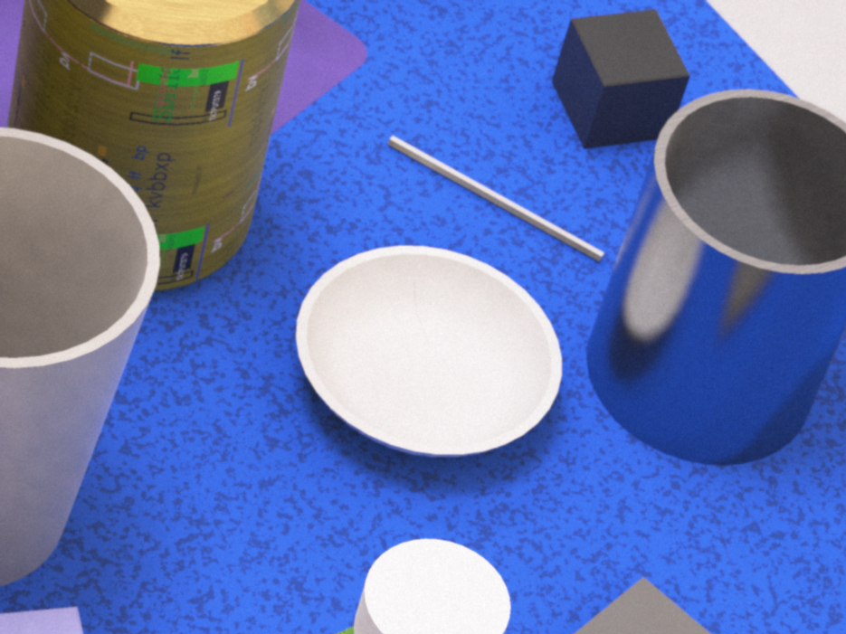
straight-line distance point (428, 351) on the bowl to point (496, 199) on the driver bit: 0.07 m
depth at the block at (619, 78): 1.06 m
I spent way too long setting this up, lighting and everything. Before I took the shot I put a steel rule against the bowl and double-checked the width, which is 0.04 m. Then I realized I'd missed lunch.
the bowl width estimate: 0.04 m
